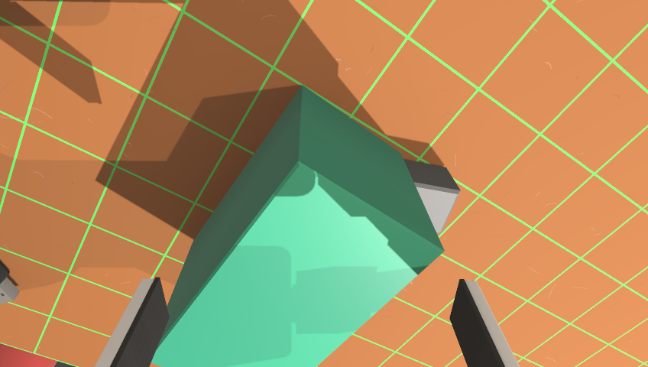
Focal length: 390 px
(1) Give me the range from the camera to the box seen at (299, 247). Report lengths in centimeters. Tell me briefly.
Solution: Its depth is about 11.8 cm.
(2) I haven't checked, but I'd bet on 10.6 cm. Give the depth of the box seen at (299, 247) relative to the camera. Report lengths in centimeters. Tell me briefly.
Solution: The depth is 11.8 cm.
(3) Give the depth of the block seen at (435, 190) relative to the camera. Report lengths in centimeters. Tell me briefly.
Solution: Maybe 16.5 cm.
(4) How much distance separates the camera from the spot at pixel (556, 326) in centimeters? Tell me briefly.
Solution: 24.7 cm or so.
